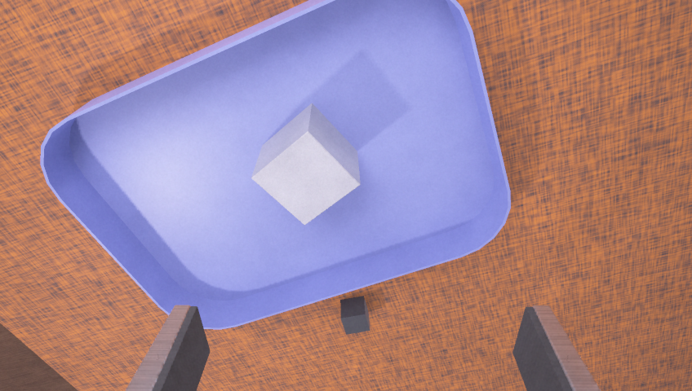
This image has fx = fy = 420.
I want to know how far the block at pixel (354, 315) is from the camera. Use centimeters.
The camera is 38.9 centimetres from the block at pixel (354, 315).
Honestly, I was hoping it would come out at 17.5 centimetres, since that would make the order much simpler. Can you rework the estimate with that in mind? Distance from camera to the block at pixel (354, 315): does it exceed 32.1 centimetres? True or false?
True
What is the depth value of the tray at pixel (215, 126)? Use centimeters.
Close to 30.9 centimetres.
